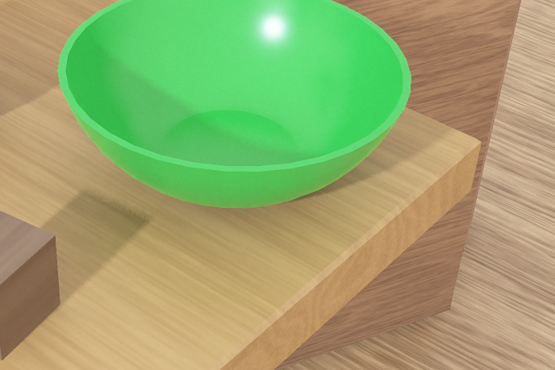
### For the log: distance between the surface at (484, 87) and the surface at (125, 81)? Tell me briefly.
About 79.2 cm, straight-line.

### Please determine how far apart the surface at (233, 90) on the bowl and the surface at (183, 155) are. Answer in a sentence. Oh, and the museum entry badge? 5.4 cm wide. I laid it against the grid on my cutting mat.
That's roughly 4.9 cm.

